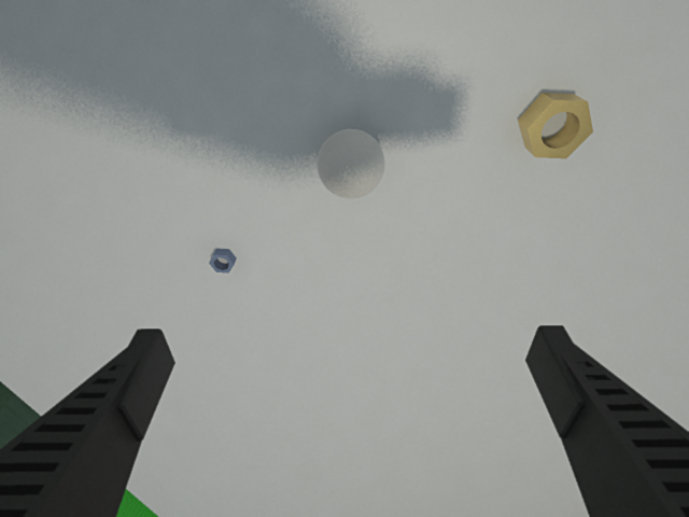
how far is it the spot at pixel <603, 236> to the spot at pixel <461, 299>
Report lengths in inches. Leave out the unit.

4.3

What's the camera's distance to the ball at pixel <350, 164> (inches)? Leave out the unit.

8.5

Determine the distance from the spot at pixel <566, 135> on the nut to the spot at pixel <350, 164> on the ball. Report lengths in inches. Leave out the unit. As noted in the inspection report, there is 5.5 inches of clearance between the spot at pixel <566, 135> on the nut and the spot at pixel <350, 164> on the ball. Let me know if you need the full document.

5.5

